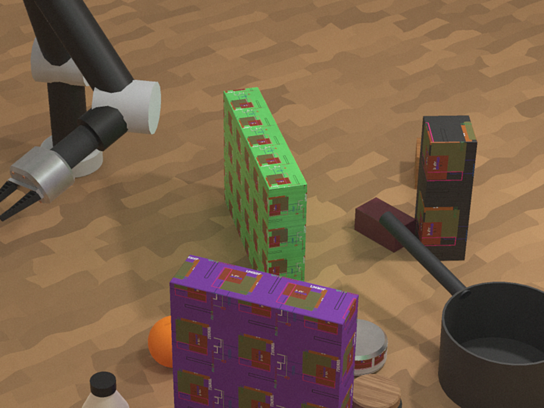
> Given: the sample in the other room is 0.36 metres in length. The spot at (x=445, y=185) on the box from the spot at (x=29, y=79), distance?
0.88 metres.
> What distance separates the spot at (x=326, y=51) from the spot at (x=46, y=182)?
0.85 metres.
